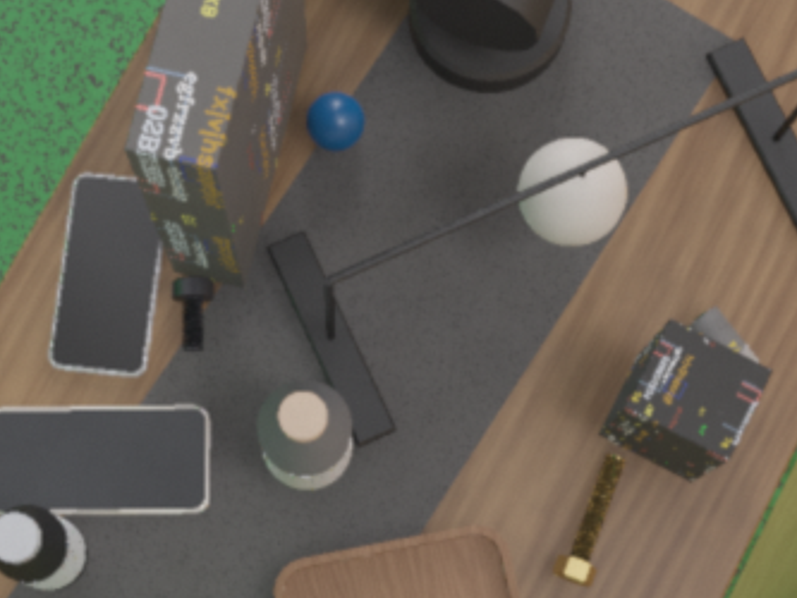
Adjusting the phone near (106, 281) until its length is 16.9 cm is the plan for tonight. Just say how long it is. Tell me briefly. close to 14.4 cm
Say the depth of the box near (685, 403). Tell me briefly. Close to 109 cm.
